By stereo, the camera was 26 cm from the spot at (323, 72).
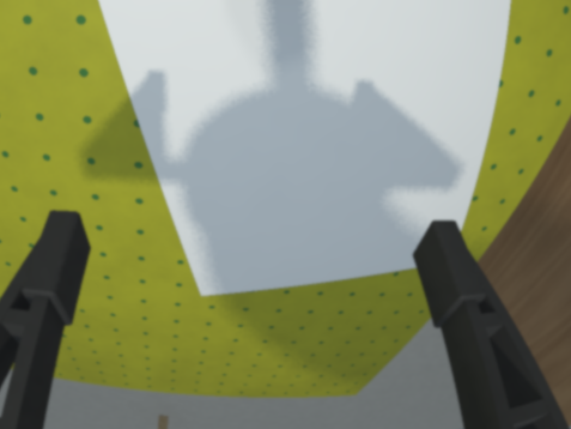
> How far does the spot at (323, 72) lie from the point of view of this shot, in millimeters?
260 millimetres
